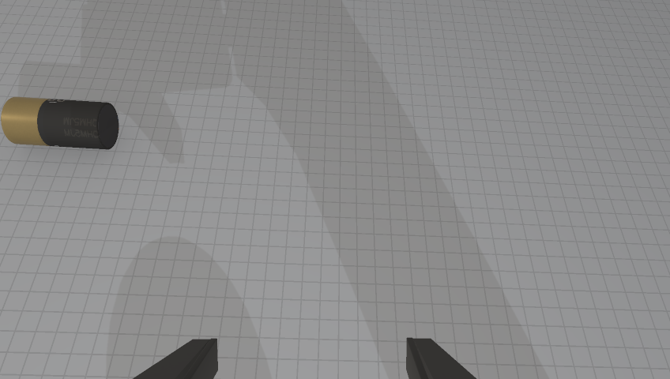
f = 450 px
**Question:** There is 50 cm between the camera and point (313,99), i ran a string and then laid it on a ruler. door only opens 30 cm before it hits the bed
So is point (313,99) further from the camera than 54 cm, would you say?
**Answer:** no

